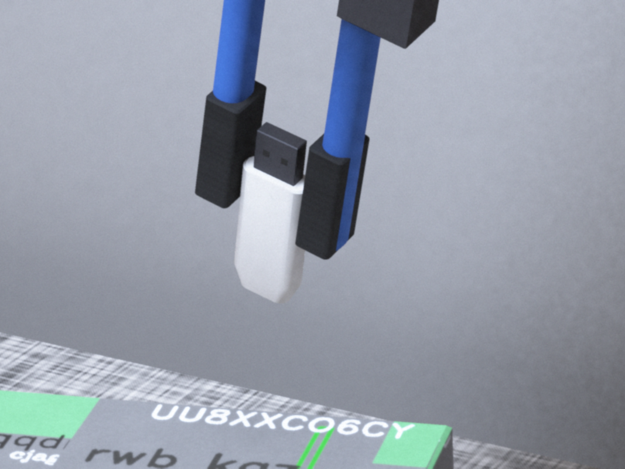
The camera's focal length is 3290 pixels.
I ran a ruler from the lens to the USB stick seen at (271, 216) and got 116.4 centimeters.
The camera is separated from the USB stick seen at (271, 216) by 116.4 centimeters.
